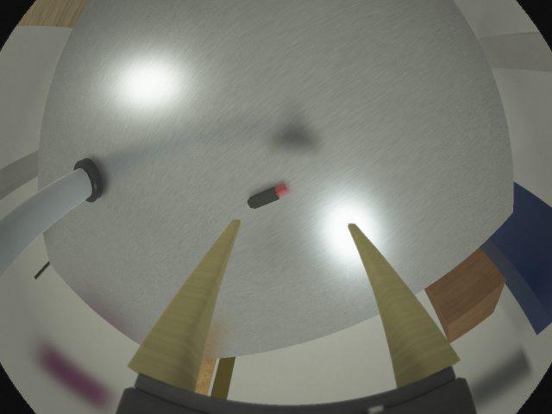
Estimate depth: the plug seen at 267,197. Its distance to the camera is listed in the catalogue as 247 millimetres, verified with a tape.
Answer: 247 millimetres.
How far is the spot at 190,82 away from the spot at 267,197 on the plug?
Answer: Approx. 179 millimetres.
